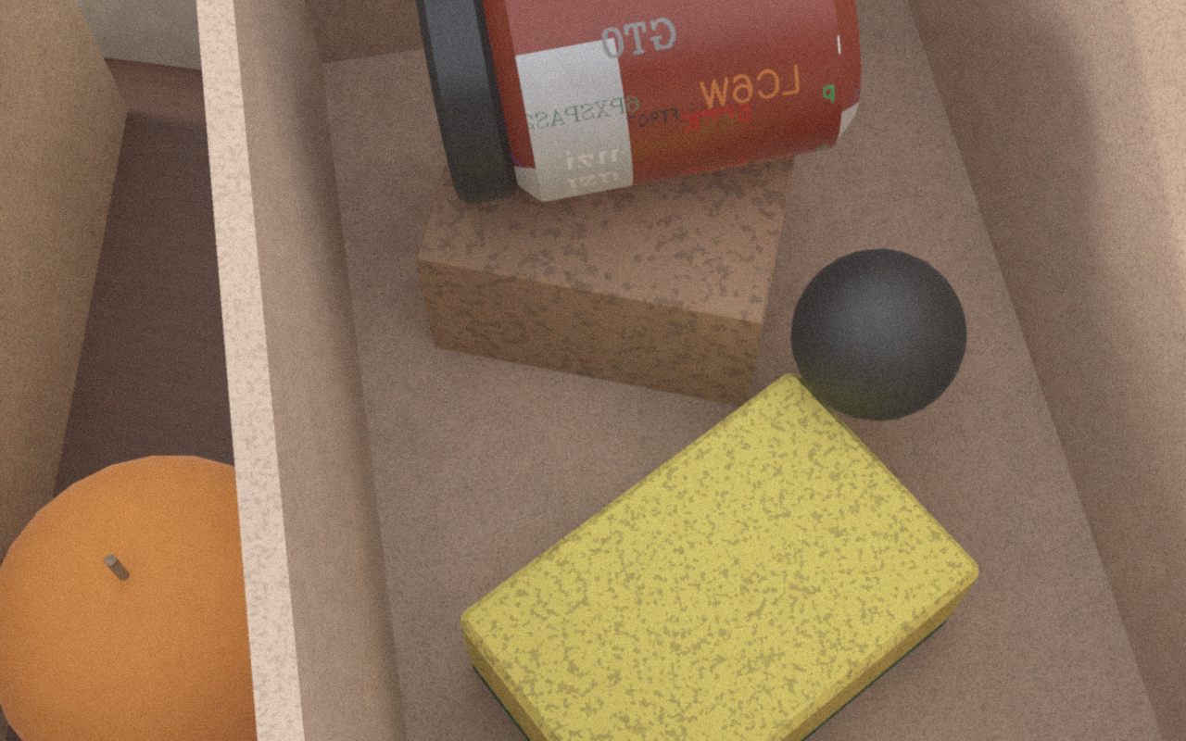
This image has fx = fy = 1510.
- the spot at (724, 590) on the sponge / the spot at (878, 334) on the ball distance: 7 centimeters.
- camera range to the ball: 35.4 centimeters.
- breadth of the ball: 4.1 centimeters.
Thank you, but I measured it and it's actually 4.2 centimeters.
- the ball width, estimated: 4.2 centimeters.
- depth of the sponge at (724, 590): 36.2 centimeters.
